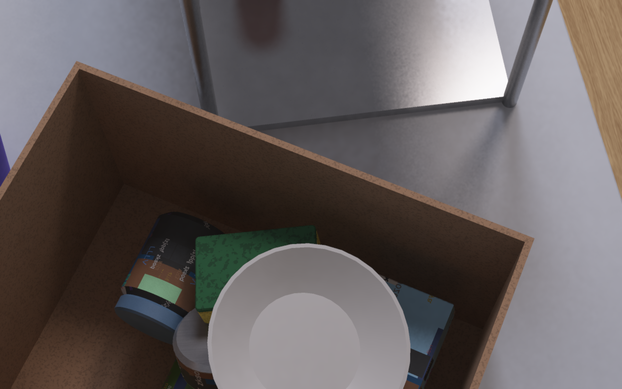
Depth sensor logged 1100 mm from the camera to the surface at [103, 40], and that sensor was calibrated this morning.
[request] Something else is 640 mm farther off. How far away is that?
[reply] 1740 mm
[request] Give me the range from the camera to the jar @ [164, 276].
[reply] 879 mm
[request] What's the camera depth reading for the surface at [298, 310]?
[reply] 813 mm
